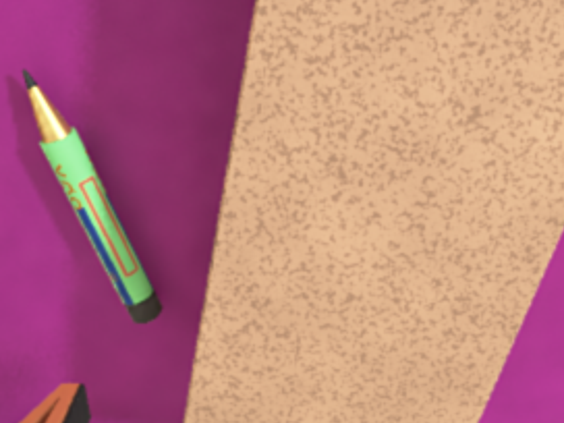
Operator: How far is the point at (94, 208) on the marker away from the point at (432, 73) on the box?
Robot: 124 mm
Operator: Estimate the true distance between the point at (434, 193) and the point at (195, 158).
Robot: 88 mm
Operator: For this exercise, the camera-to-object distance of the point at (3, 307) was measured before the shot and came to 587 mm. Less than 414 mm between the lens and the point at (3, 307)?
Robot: no
